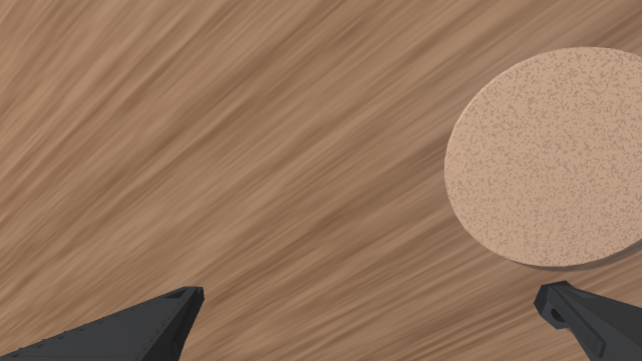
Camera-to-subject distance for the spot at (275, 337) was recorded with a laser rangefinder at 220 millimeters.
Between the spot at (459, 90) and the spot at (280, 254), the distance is 114 millimeters.
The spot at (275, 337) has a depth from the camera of 220 millimeters.
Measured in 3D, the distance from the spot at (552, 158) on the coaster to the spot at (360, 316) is 117 millimeters.
